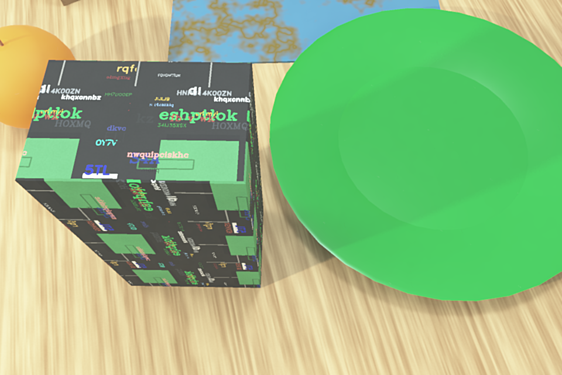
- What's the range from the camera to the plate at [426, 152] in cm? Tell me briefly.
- 39.5 centimetres.
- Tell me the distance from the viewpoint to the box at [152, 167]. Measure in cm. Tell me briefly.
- Roughly 20 centimetres.
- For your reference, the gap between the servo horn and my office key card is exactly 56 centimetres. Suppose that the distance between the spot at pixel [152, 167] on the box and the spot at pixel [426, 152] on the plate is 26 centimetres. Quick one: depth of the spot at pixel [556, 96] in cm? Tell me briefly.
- The camera is 40.8 centimetres from the spot at pixel [556, 96].
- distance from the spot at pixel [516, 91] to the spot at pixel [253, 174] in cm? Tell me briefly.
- It comes to 28.2 centimetres.
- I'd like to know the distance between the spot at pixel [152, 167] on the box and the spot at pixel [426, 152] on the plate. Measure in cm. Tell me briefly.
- Straight line: 26 centimetres.
